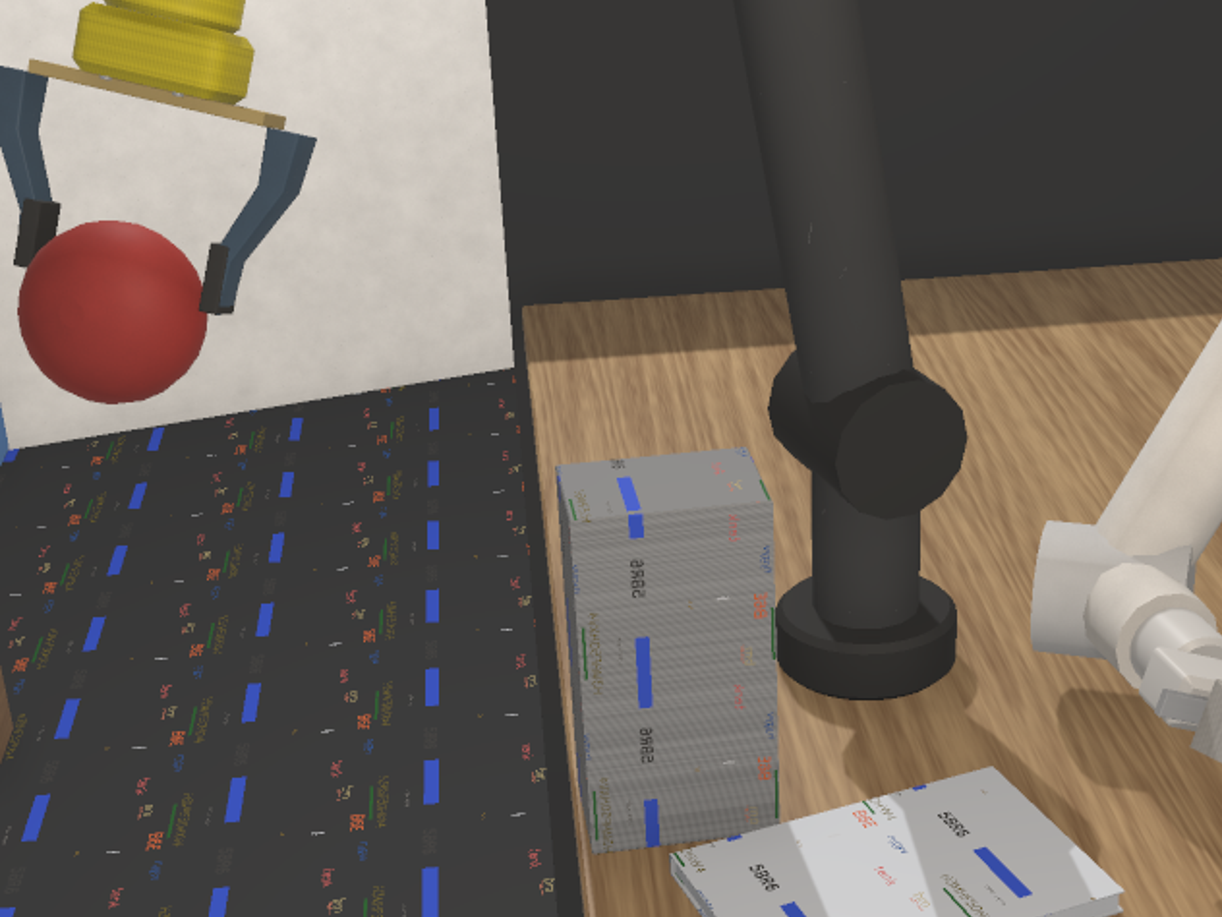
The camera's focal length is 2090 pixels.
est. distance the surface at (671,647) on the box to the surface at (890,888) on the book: 0.15 m.
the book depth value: 0.962 m.
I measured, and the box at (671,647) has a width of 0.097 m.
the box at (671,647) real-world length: 0.191 m.
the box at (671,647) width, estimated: 0.097 m.
